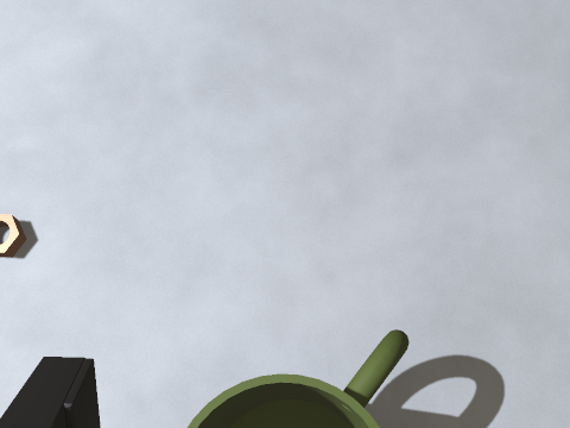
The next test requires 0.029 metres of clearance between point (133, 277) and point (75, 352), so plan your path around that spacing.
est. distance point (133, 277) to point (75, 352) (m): 0.044
